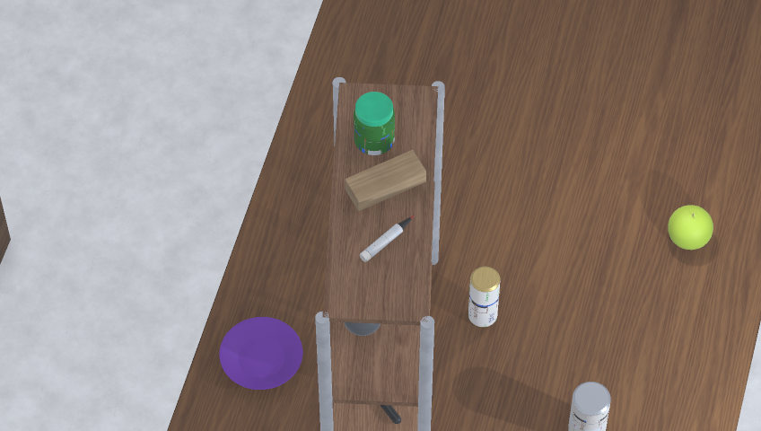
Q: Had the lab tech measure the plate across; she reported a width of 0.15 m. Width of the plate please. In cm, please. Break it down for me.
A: Physical span = 15.0 cm (your figure)
So the width is 15.0 cm.
